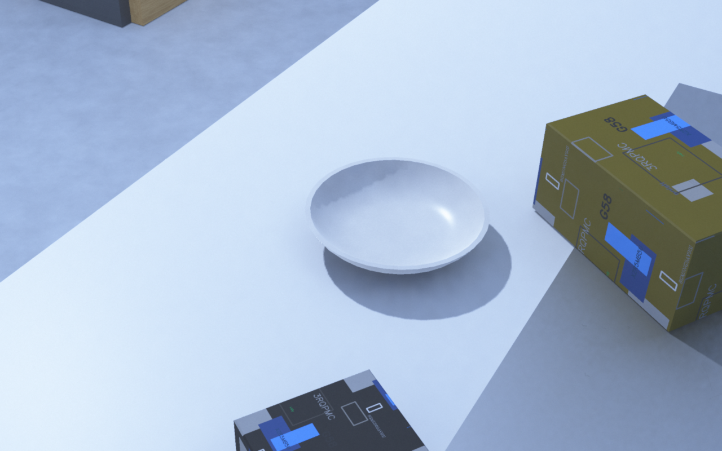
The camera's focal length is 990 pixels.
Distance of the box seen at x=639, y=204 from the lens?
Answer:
about 512 millimeters
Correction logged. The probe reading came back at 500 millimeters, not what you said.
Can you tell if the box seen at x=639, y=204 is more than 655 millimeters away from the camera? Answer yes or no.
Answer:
no
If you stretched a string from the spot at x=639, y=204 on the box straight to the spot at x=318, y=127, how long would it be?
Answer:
about 233 millimeters
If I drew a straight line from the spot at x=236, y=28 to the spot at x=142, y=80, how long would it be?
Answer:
about 295 millimeters
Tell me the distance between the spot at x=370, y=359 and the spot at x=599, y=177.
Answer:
about 155 millimeters
